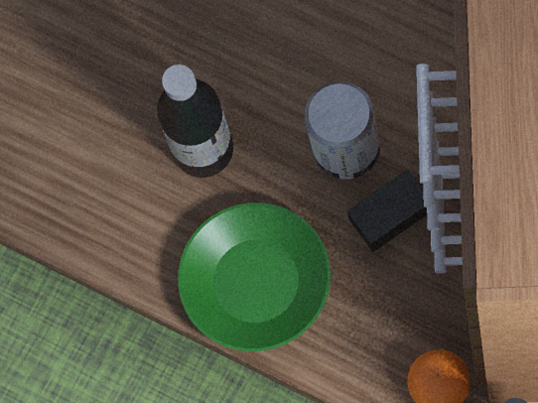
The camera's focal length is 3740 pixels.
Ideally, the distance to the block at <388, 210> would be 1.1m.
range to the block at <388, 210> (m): 3.61
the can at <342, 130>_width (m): 0.06
